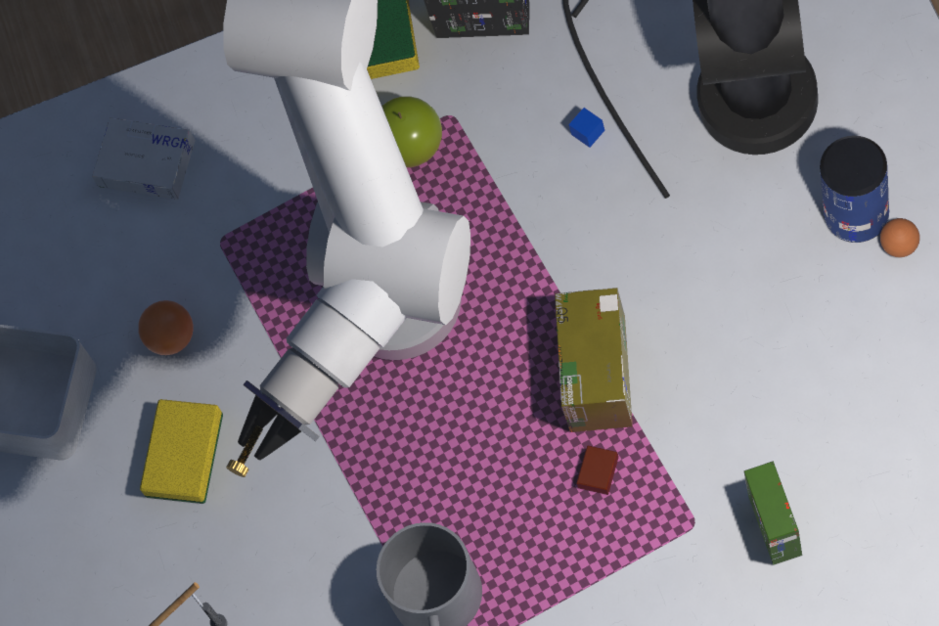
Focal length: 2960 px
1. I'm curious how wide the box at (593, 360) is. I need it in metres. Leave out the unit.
0.07
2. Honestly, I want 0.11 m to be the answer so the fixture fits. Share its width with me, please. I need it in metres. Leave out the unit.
0.07
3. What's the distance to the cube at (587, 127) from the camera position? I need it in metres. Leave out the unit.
3.08
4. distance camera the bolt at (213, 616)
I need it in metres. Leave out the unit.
2.69
